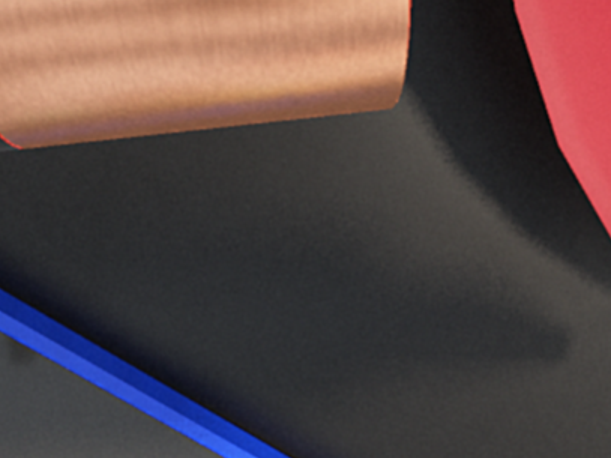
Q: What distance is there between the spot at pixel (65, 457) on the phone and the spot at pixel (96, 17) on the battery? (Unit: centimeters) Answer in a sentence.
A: The segment joining the spot at pixel (65, 457) on the phone and the spot at pixel (96, 17) on the battery has a length of 8.2 cm.
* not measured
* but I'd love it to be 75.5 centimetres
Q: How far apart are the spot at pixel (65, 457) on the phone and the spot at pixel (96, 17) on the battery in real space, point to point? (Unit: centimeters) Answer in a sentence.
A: The segment joining the spot at pixel (65, 457) on the phone and the spot at pixel (96, 17) on the battery has a length of 8.2 cm.
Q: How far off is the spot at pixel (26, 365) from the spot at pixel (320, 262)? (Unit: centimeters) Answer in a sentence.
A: The straight-line distance between the spot at pixel (320, 262) and the spot at pixel (26, 365) is 5 cm.
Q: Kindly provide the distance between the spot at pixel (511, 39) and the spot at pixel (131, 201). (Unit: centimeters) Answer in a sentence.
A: Taking depth into account, the spot at pixel (511, 39) and the spot at pixel (131, 201) are 6.1 cm apart.
